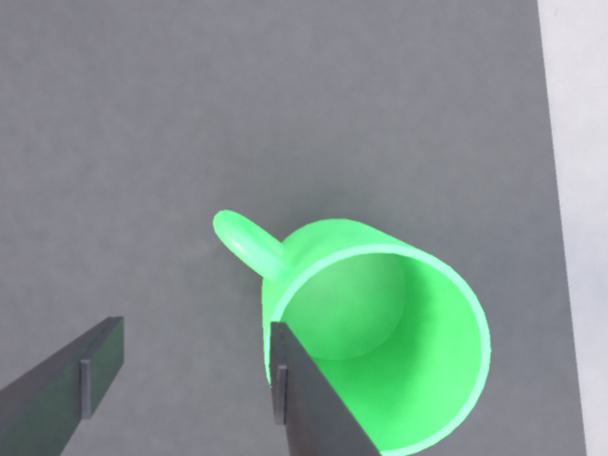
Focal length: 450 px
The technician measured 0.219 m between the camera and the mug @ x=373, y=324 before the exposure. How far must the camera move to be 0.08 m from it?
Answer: 0.139 m
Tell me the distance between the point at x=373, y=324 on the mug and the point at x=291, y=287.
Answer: 0.091 m
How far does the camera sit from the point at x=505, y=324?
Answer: 0.229 m
